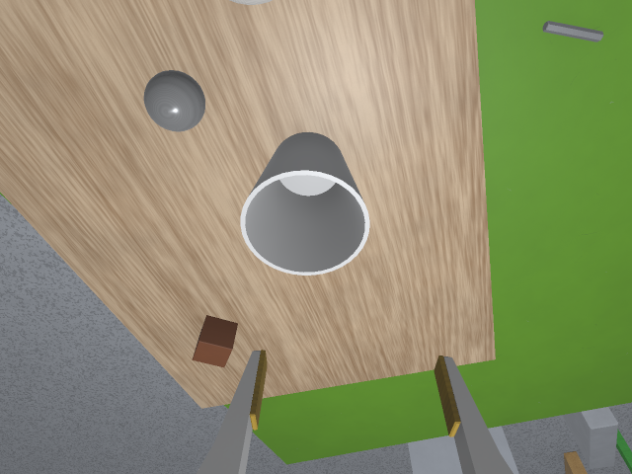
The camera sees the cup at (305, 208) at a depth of 32 centimeters.
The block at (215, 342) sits 40.9 centimeters from the camera.
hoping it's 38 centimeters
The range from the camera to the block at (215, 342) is 40.9 centimeters.
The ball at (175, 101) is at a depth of 25 centimeters.
